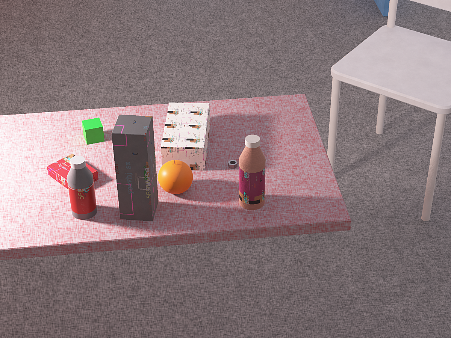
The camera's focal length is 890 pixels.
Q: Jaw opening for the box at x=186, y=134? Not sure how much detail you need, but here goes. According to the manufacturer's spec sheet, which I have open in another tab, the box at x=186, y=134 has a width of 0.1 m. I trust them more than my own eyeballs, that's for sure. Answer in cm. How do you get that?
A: Actual span = 10.0 cm (from the question)
Answer: 10.0 cm
